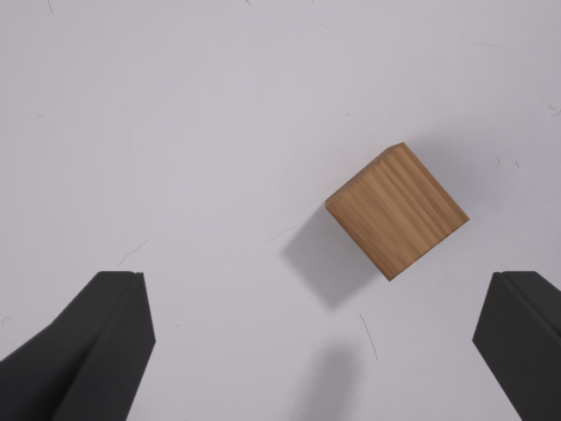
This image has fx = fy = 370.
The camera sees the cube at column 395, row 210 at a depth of 12 cm.
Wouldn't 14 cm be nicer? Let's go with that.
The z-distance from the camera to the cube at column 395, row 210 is 12 cm.
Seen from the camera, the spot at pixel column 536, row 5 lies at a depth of 13 cm.
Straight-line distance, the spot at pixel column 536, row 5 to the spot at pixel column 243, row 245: 14 cm.
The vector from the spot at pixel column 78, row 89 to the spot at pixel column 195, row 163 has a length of 6 cm.
